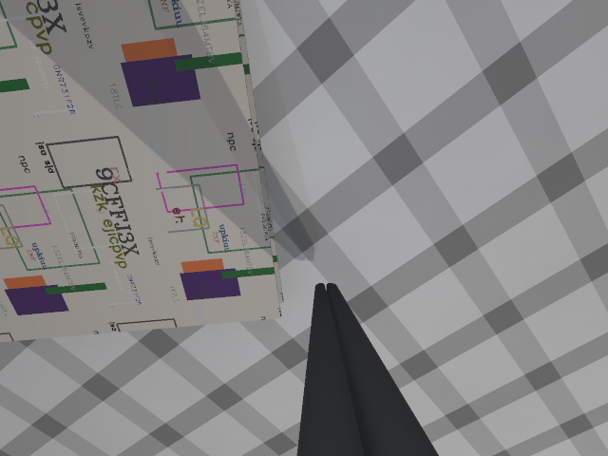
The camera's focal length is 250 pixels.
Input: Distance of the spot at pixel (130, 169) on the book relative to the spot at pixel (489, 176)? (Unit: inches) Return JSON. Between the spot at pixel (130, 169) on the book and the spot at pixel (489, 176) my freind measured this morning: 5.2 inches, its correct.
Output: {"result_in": 5.2}
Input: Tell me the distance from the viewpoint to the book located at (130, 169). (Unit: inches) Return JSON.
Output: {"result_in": 3.4}
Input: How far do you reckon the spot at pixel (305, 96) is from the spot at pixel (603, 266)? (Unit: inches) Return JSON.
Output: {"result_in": 5.8}
